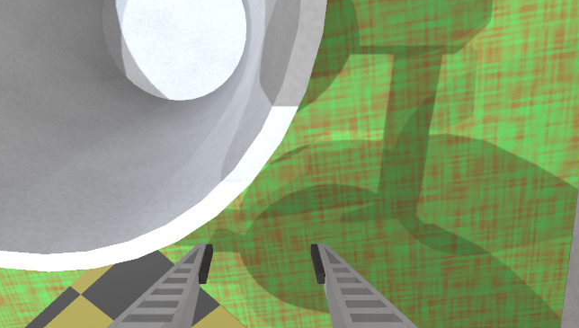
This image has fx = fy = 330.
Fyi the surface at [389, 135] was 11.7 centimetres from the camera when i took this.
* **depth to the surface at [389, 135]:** 11.7 centimetres.
